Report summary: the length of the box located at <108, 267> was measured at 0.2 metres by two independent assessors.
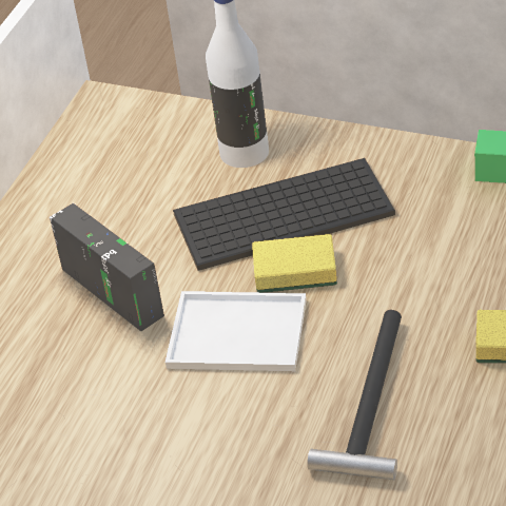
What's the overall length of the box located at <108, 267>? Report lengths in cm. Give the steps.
Physical span = 20.0 cm (from the question)
No estimate is needed, so the answer is 20.0 cm.
